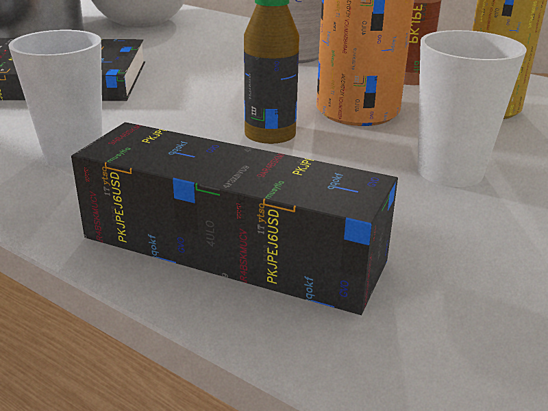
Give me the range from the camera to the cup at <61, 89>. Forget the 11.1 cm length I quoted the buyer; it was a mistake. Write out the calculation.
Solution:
Actual size ≈ 11.5 cm
Edges: (54, 30), (57, 166)
Size in pixels = sqrt((57 - 54)^2 + (166 - 30)^2) = 136 px
Focal length ≈ 640 px
Distance = focal length * actual size / size in pixels = 640 * 11.5 / 136 = 54.1 cm
